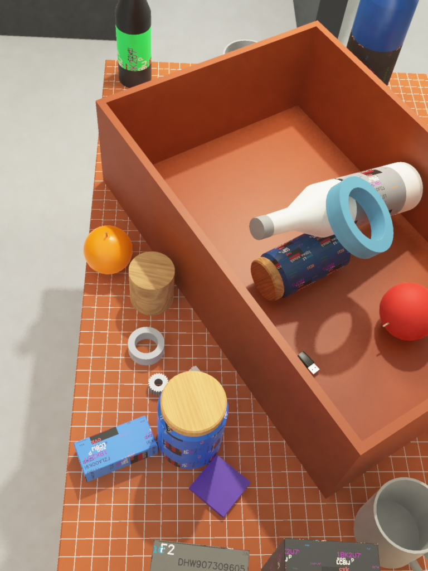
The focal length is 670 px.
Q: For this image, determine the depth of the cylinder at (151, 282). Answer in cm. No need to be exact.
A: 91
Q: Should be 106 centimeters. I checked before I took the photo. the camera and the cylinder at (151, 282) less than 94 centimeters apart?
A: No.
